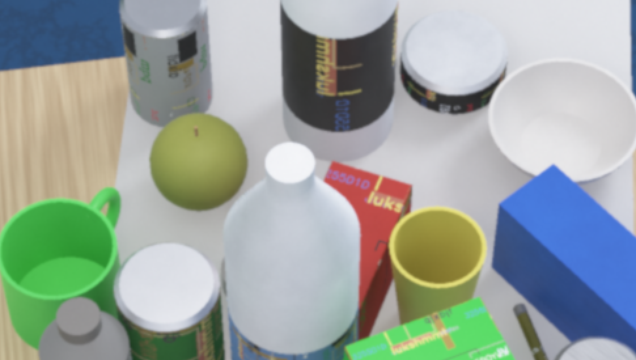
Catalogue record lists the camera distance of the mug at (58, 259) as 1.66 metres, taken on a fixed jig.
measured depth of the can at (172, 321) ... 1.5 metres
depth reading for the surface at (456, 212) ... 1.57 metres
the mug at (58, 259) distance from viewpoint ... 1.66 metres
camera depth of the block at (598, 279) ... 1.55 metres
